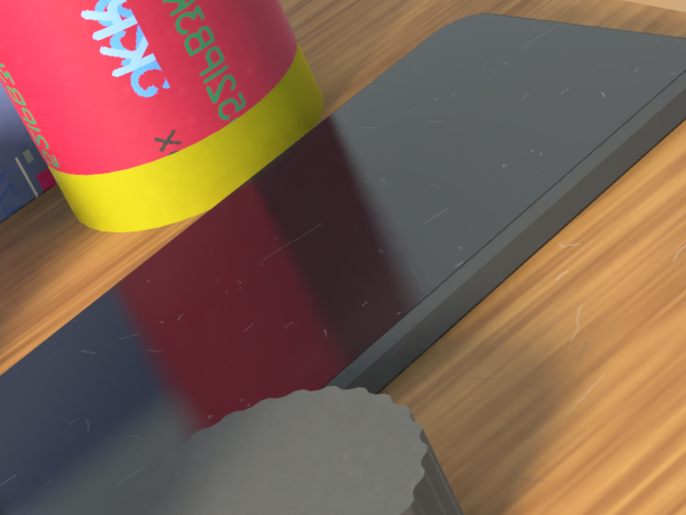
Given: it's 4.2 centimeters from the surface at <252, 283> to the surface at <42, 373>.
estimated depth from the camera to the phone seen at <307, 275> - 36.5 centimeters
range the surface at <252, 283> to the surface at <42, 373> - 4.2 centimeters
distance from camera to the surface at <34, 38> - 40.3 centimeters
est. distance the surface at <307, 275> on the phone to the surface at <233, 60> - 6.6 centimeters
